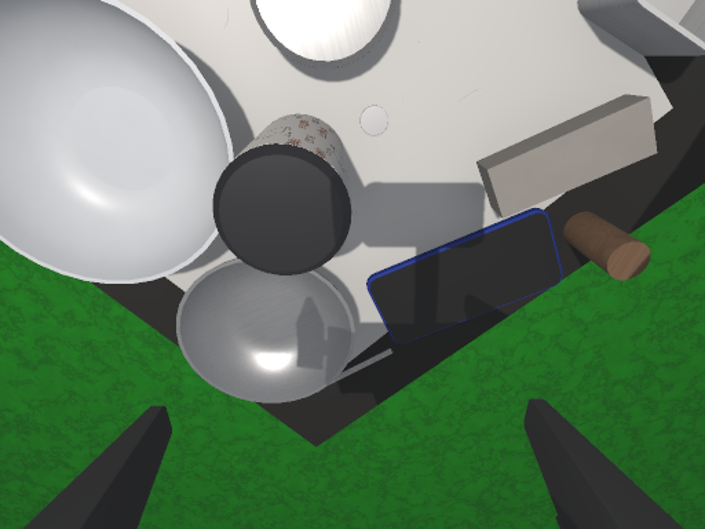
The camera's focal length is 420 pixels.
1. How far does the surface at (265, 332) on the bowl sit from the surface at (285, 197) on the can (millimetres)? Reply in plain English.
roughly 201 mm
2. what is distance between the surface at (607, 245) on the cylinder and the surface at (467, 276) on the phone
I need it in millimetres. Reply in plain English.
Straight line: 101 mm.
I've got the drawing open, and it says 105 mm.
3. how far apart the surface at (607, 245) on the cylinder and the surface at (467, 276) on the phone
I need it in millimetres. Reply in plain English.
Straight line: 105 mm.
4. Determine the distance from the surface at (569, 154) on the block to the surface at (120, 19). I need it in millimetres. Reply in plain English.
Straight line: 300 mm.
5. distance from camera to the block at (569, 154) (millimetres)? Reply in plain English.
The depth is 296 mm.
